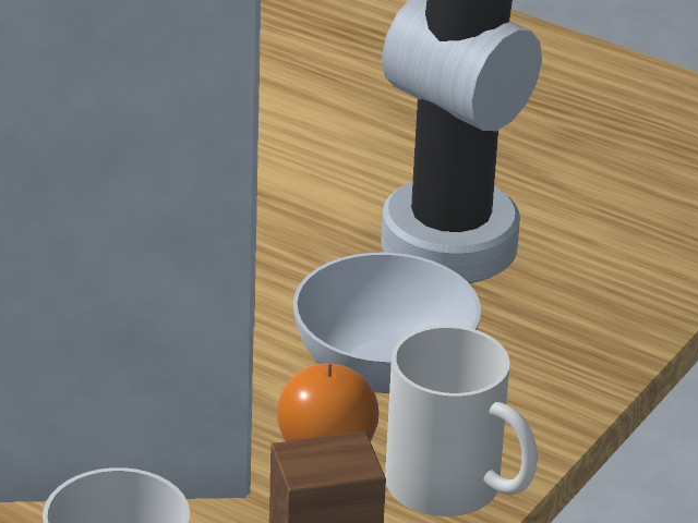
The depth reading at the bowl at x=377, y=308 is 200 cm.
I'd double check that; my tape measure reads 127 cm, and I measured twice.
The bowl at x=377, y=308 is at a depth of 127 cm.
